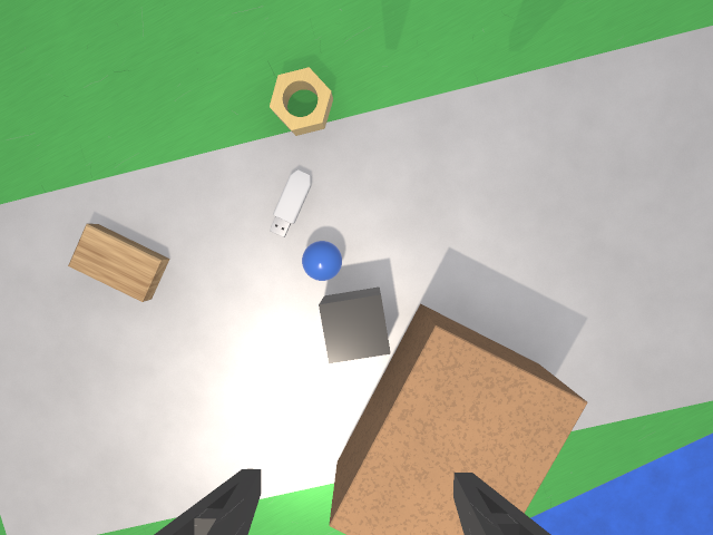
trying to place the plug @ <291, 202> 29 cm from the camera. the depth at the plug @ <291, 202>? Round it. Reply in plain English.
Roughly 34 cm.
